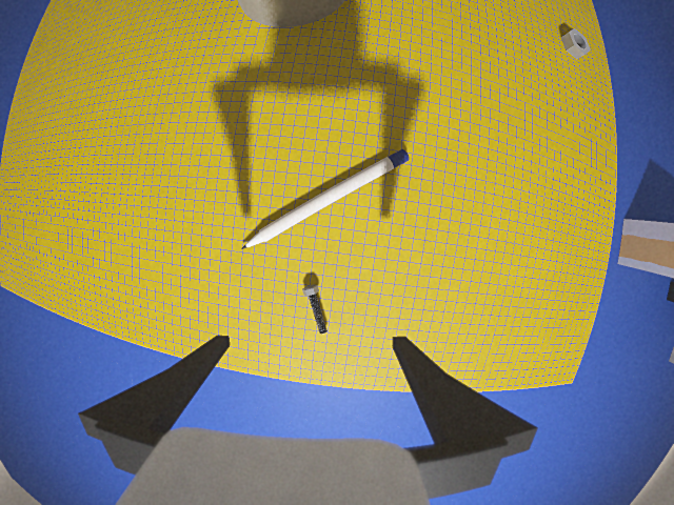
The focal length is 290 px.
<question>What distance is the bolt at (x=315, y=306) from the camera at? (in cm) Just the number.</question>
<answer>19.3</answer>
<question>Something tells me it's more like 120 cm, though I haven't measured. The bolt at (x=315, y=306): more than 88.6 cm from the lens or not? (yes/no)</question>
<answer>No.</answer>
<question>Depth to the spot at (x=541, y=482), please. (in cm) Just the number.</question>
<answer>111.8</answer>
